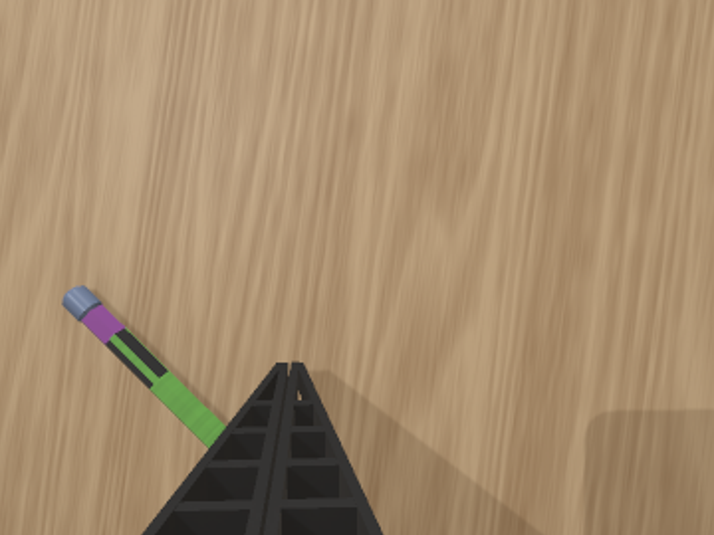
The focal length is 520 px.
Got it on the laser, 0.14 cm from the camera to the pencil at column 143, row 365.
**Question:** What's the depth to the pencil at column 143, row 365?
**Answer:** I think there's been a mix-up: it looks like 0.14 m, not 0.14 cm.

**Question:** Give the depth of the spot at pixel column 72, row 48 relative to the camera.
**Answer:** Roughly 0.151 m.

